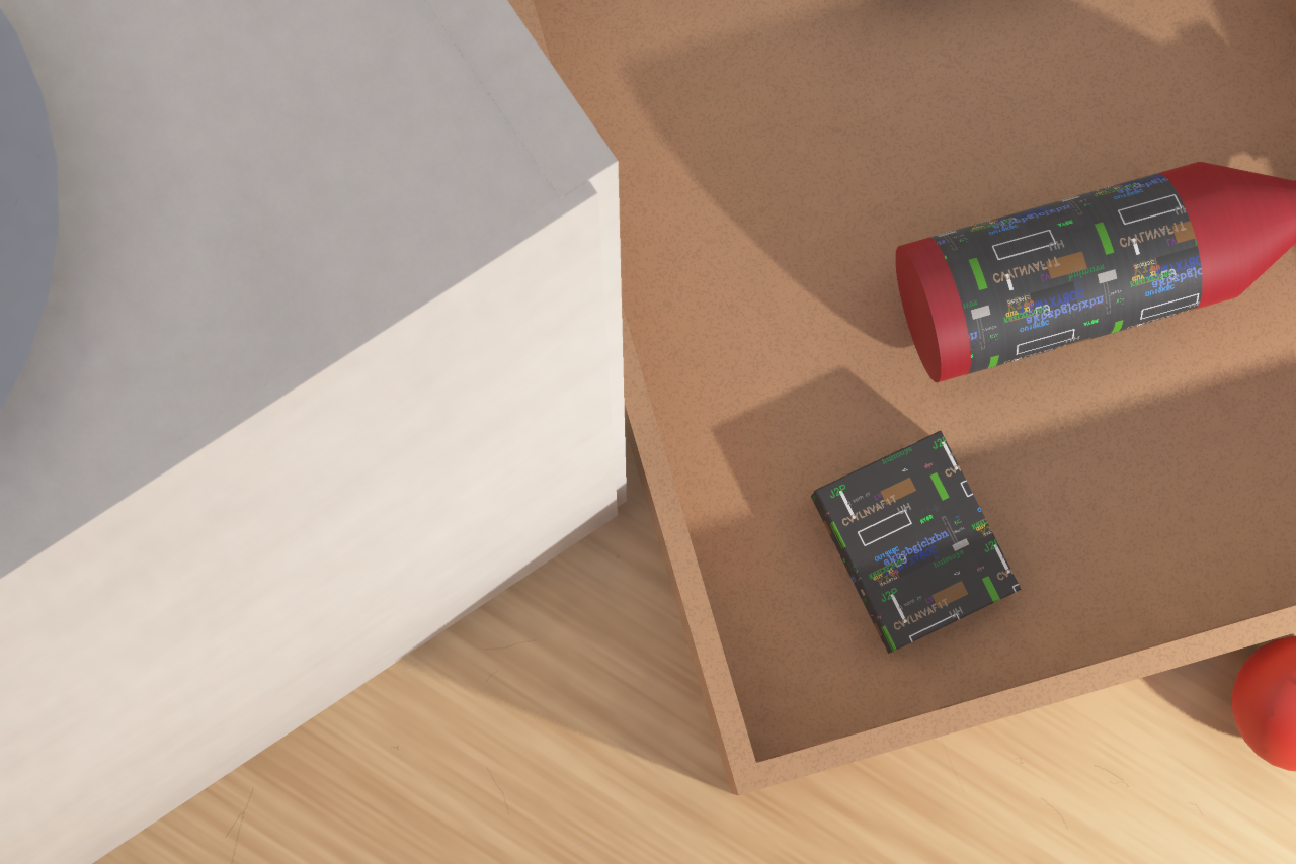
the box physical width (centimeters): 7
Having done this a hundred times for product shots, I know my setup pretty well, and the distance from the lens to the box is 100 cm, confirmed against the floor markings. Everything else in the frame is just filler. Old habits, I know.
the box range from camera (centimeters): 100
